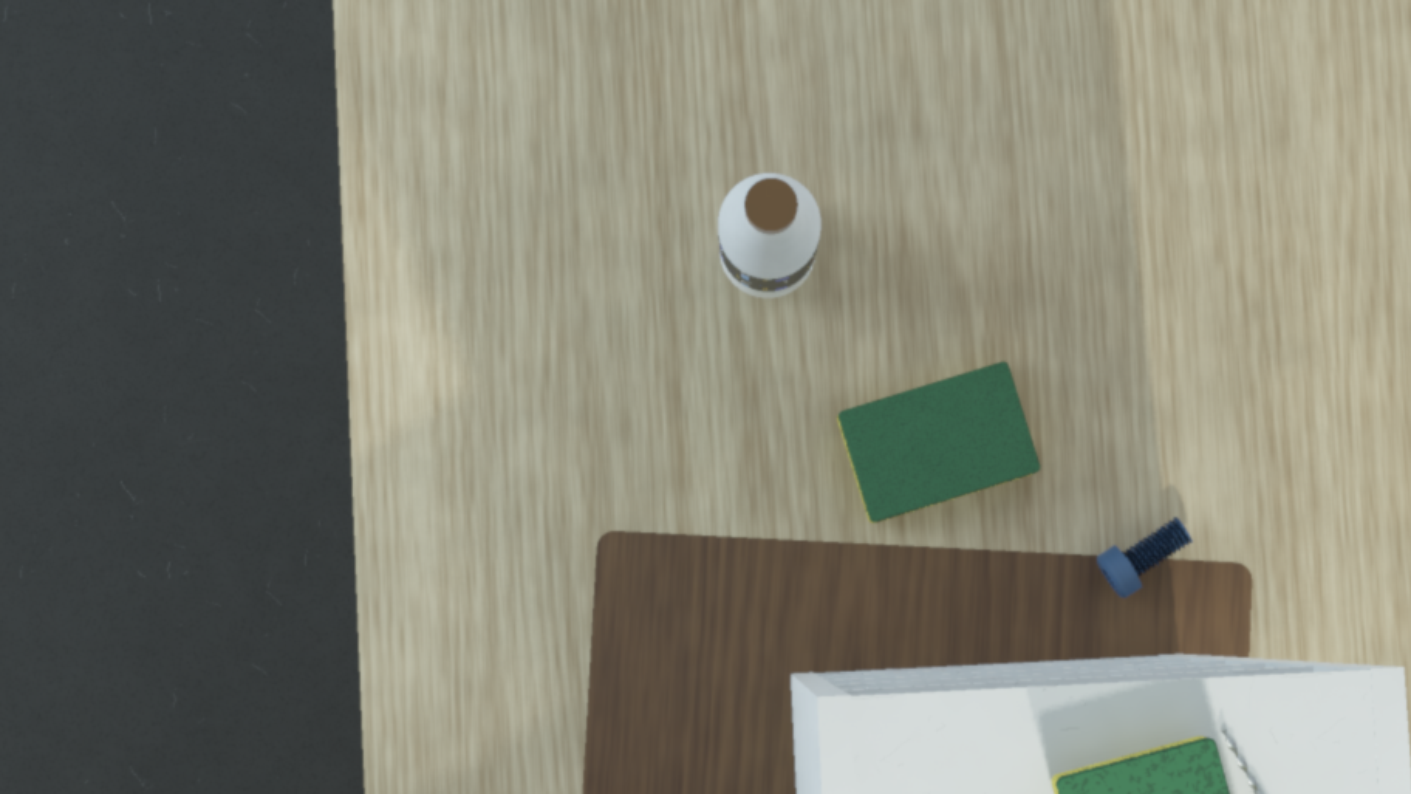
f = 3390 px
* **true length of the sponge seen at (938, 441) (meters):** 0.11
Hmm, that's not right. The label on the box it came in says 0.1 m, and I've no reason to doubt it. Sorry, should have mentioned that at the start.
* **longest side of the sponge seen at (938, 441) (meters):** 0.1
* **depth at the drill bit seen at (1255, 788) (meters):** 1.26
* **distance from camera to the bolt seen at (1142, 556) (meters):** 1.9
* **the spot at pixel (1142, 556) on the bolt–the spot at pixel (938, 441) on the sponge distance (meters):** 0.13
